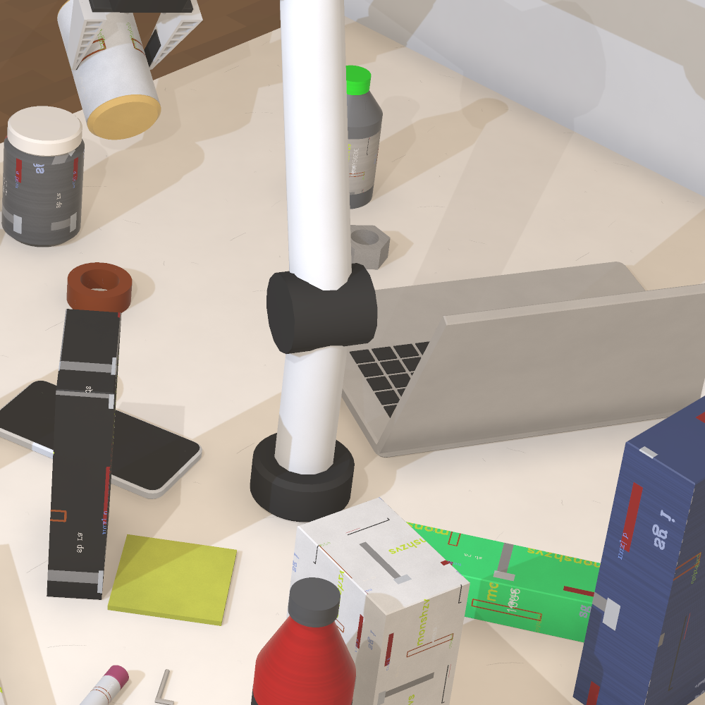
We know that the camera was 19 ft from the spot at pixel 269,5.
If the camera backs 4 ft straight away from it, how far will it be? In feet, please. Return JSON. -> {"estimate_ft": 23}
